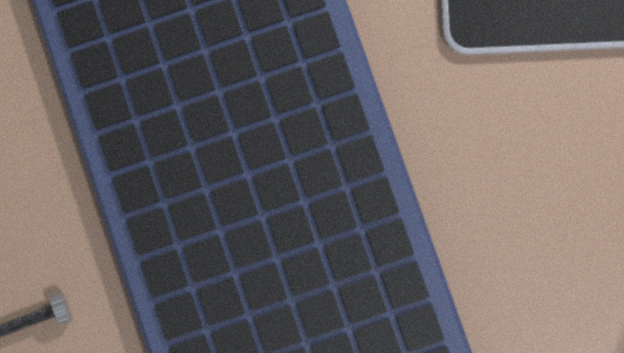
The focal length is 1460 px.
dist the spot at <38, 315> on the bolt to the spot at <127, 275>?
4.2 cm

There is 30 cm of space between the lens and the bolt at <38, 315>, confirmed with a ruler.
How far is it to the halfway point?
15 cm

